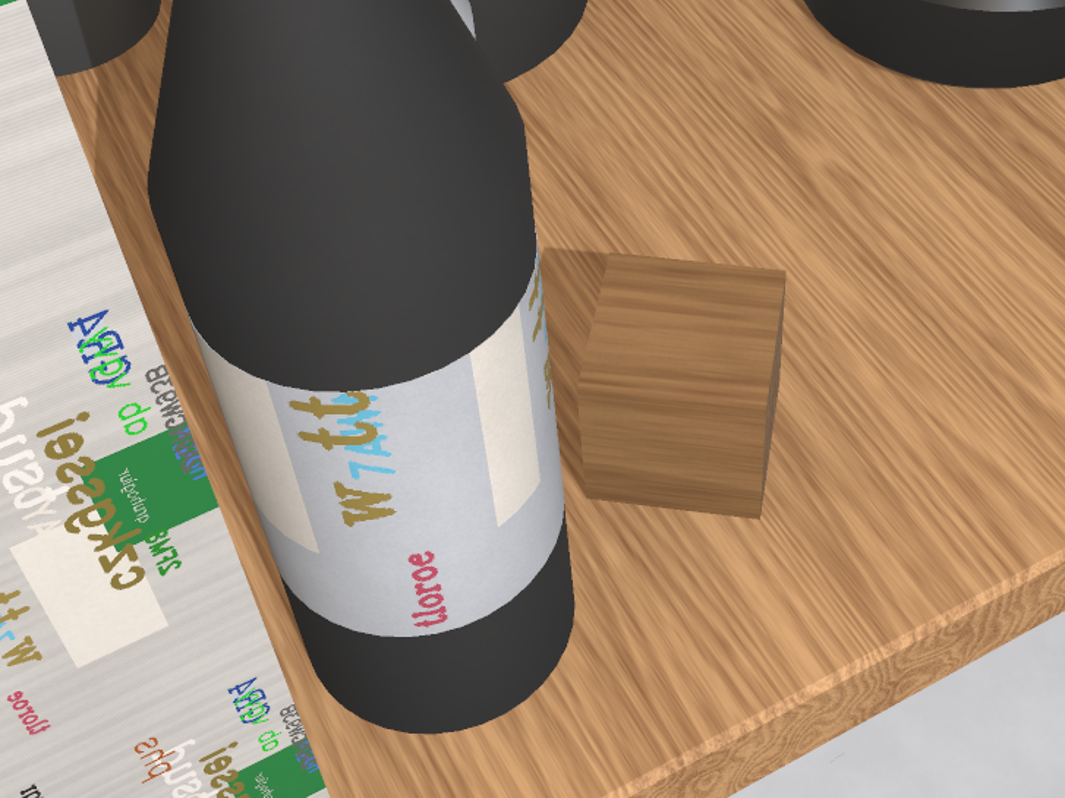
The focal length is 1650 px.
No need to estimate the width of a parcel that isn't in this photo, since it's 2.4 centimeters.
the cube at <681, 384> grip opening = 4.2 centimeters
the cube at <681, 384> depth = 35.5 centimeters
